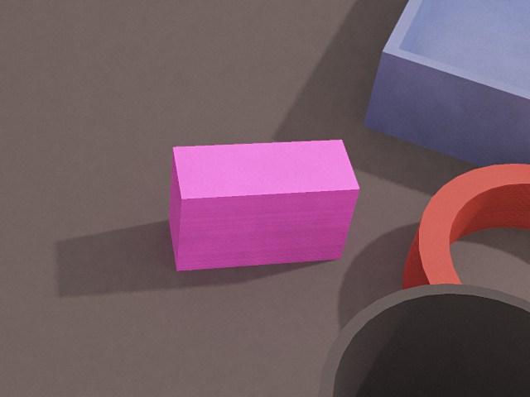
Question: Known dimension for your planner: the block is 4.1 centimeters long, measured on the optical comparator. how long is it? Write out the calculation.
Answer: Physical size = 4.1 cm (given)
There's nothing to calculate: the length is 4.1 cm.
